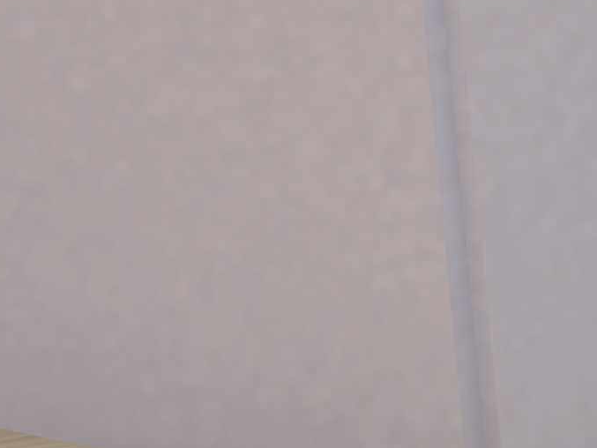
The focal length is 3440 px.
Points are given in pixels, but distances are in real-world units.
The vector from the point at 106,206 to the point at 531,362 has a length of 9.2 cm.
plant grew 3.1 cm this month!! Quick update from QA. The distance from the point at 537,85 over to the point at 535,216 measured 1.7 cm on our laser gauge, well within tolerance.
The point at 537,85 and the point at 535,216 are 1.7 cm apart.
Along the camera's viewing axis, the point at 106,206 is 52.1 cm out.
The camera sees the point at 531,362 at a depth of 45.1 cm.
